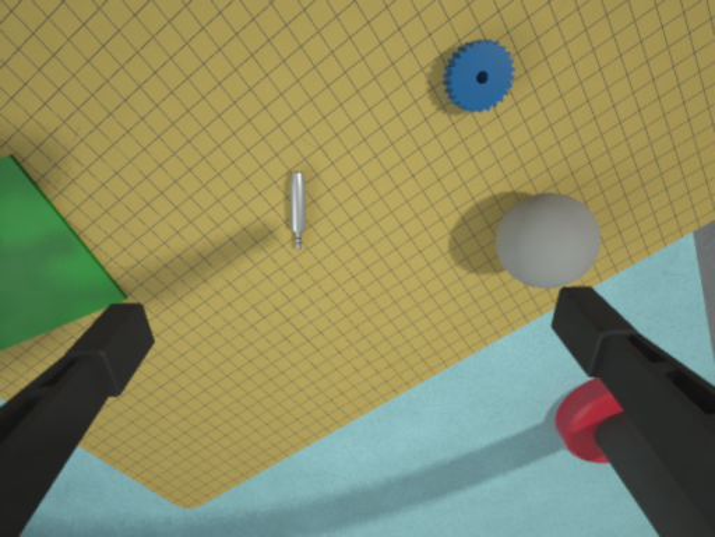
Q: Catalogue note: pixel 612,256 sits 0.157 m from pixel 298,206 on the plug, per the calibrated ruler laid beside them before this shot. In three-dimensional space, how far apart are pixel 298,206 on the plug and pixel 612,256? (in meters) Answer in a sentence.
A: Measured point to point, pixel 298,206 on the plug and pixel 612,256 are 0.157 m apart.
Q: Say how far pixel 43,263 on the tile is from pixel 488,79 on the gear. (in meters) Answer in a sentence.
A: From pixel 43,263 on the tile to pixel 488,79 on the gear it is 0.206 m.
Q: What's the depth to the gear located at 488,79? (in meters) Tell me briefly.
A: The depth of the gear located at 488,79 is 0.151 m.
